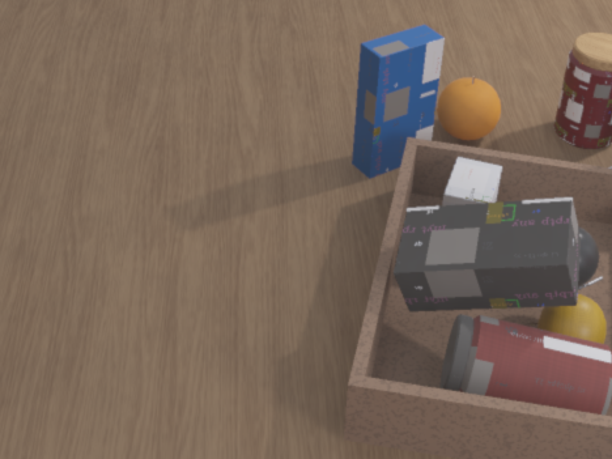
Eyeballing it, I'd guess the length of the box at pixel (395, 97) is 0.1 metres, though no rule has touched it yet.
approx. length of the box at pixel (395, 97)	0.18 metres.
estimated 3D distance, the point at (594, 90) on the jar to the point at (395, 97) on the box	0.27 metres.
